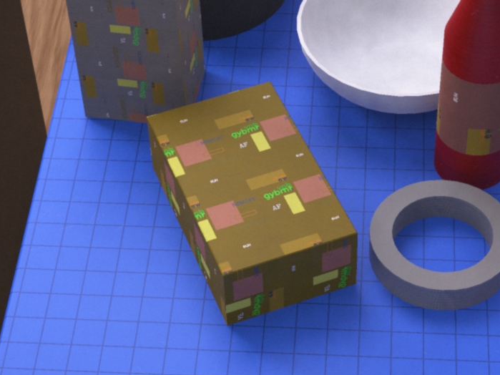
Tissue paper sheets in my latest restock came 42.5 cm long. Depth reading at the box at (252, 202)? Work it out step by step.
Actual size ≈ 11.8 cm
Edge pixels: (183, 232), (319, 168)
Size in pixels = √((319 − 183)² + (232 − 168)²) = 150 px
Focal length ≈ 1480 px
Distance = focal length × actual size / size in pixels = 1480 × 11.8 / 150 = 116.4 cm
